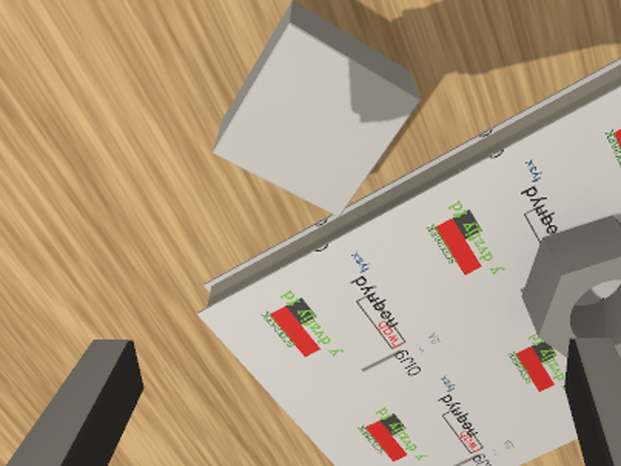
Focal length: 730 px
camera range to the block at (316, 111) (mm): 188
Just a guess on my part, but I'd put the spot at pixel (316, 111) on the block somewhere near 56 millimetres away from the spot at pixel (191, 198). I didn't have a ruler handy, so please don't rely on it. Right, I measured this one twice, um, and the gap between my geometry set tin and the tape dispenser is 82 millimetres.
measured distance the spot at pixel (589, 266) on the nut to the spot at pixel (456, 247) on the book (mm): 40
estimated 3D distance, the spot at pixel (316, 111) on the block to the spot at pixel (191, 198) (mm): 59
